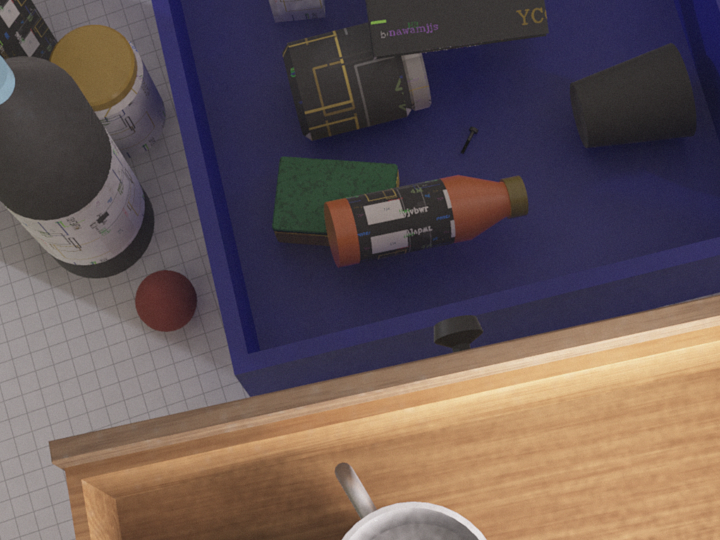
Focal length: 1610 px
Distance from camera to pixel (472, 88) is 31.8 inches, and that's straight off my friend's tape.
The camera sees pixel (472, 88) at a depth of 31.8 inches.
